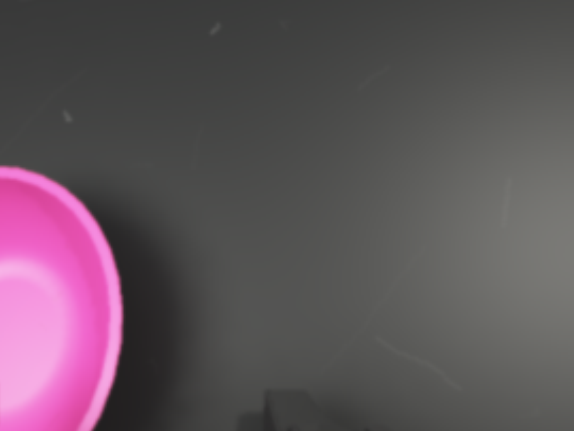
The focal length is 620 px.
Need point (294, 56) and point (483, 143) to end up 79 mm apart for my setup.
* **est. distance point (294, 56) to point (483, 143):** 66 mm
